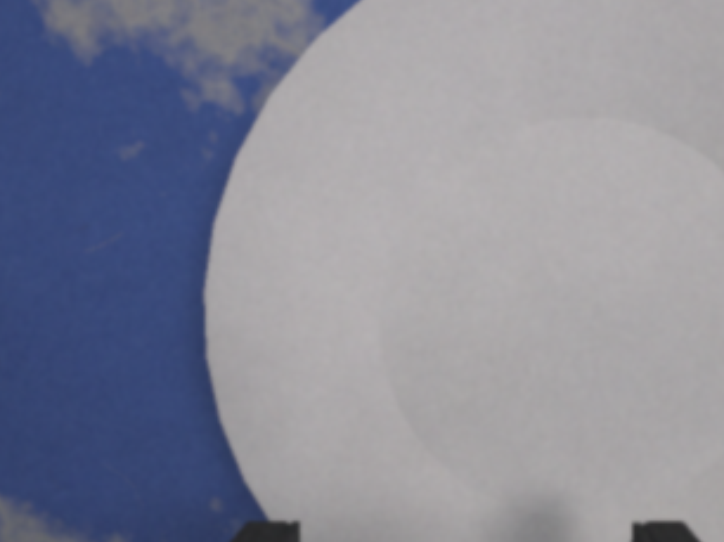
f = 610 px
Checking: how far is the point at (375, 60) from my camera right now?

approx. 14.4 cm

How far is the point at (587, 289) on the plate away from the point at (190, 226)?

approx. 10.3 cm

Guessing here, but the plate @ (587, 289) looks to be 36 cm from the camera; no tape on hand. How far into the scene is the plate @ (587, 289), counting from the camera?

approx. 14.8 cm

